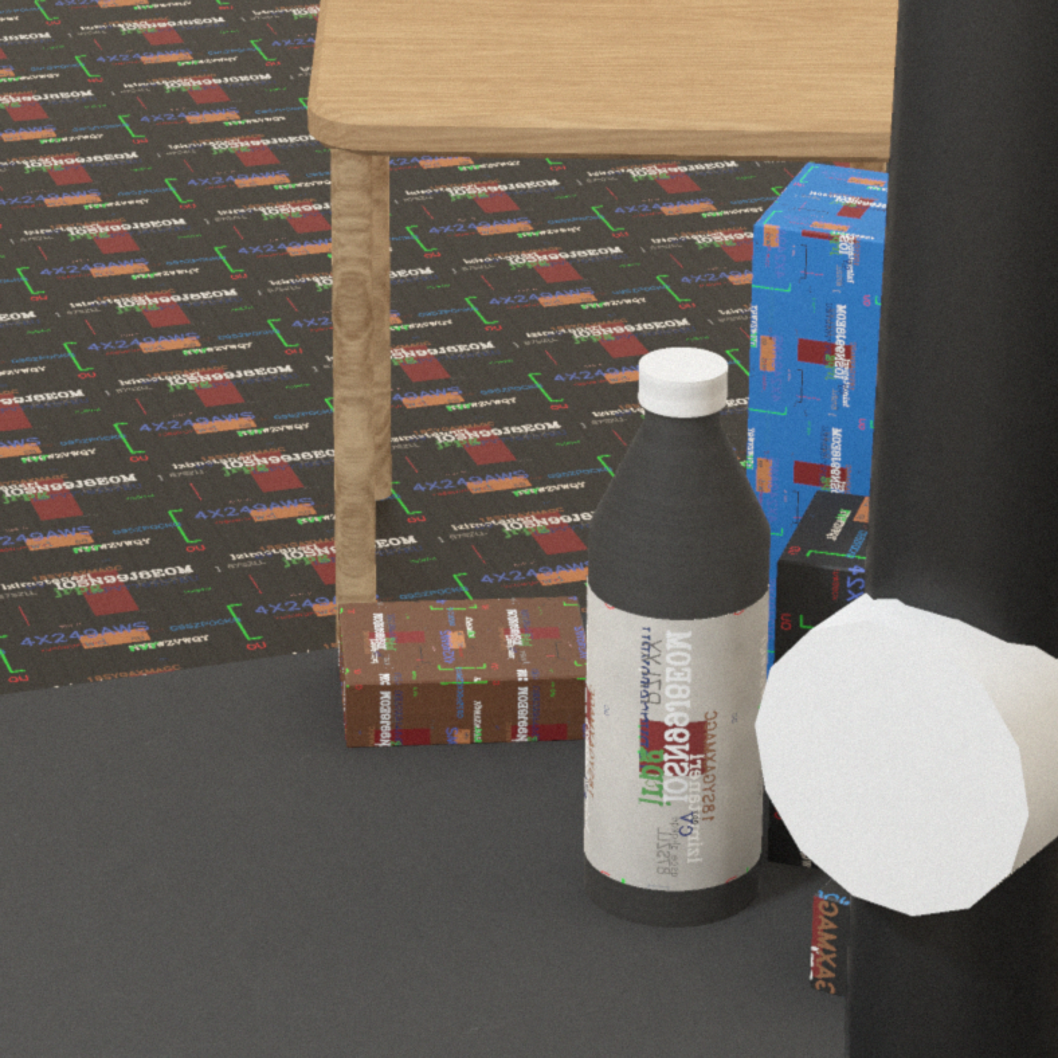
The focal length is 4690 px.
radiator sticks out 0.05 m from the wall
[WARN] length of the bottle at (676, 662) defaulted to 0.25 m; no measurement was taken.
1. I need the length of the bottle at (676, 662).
0.21 m.
